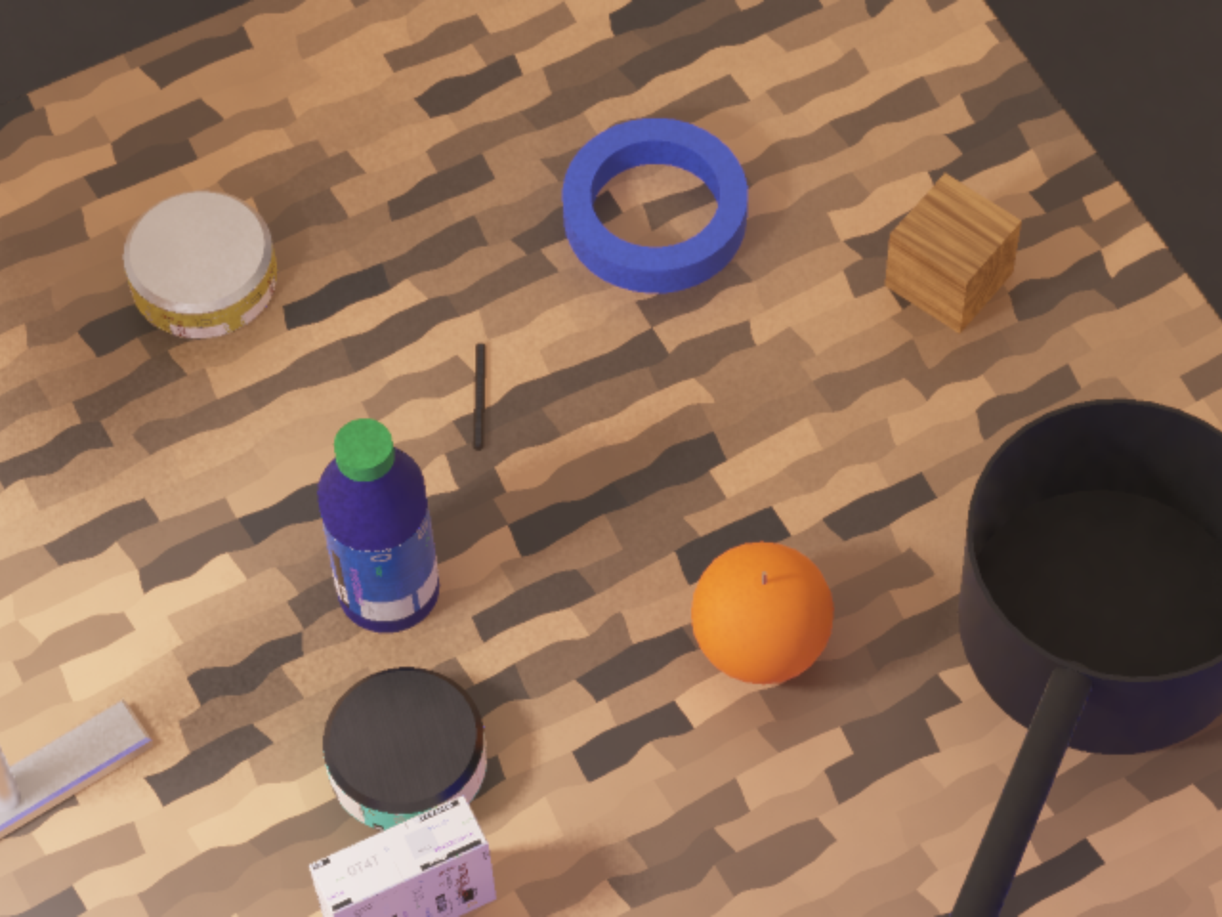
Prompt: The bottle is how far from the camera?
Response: The depth is 1.63 metres.

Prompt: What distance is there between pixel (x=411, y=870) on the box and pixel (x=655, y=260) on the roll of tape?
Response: They're about 0.42 metres apart.

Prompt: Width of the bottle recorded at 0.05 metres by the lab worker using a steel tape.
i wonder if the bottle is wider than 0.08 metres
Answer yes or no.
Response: no

